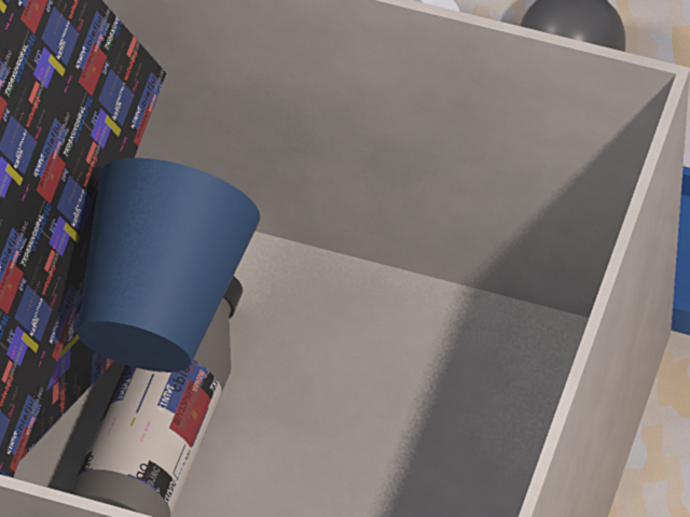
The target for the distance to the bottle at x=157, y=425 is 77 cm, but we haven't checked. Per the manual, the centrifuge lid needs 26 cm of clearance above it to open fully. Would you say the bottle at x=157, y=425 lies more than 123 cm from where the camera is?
yes
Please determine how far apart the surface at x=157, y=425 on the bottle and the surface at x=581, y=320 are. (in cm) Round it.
~23 cm
